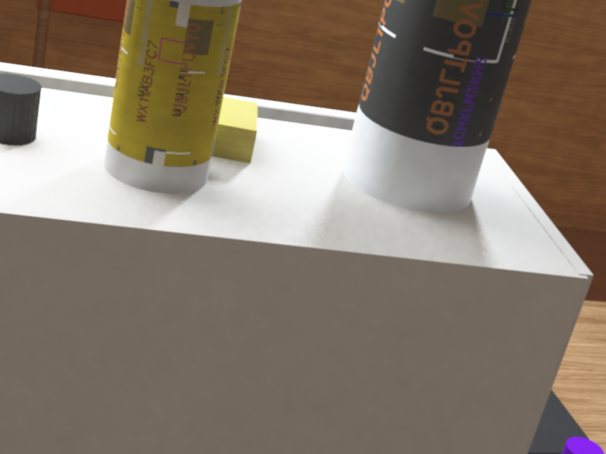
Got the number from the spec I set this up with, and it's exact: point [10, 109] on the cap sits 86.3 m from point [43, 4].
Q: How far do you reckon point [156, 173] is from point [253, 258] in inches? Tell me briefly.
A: The distance is about 2.7 inches.
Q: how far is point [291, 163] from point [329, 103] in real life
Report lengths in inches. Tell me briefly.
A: ~113.9 inches
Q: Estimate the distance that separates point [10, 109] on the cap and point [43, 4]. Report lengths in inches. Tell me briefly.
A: That 86.3 m doesn't fit this picture. I'd estimate 86.3 inches.
